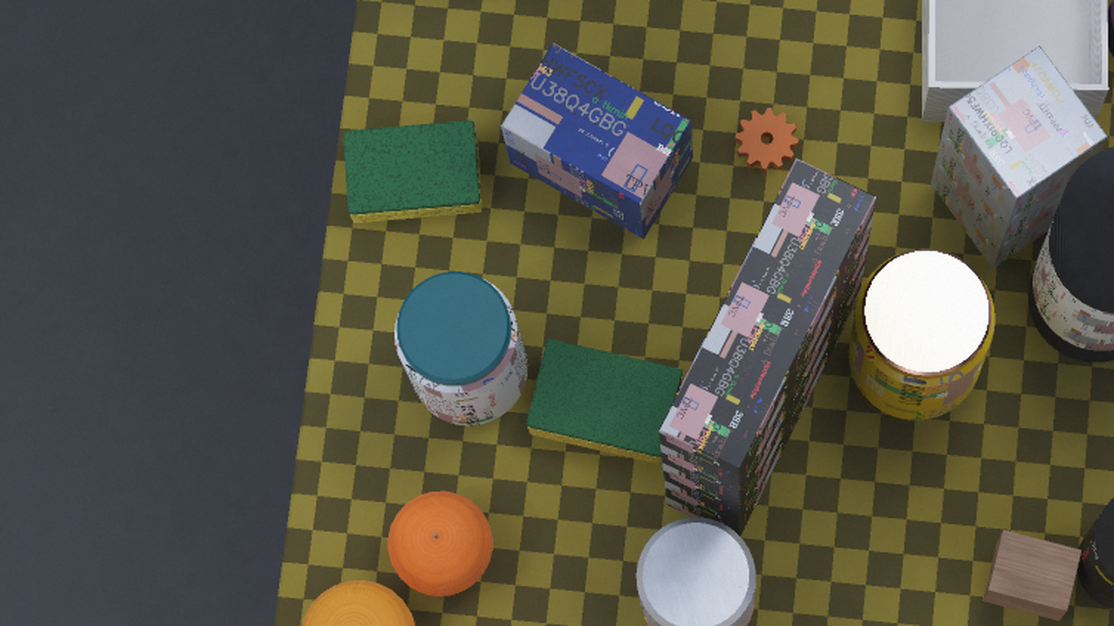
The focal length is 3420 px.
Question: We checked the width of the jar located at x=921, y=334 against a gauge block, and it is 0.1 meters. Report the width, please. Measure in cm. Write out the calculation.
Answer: Actual size = 10.0 cm (as stated)
There's nothing to calculate: the width is 10.0 cm.
